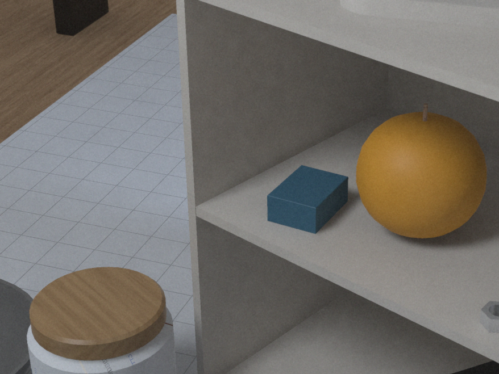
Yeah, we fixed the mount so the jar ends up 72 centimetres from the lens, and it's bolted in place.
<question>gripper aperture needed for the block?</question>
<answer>4.8 centimetres</answer>
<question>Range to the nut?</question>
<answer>63.8 centimetres from the camera.</answer>
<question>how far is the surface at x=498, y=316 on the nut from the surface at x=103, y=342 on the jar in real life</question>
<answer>It comes to 26.2 centimetres.</answer>
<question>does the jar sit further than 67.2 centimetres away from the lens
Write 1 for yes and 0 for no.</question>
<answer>1</answer>
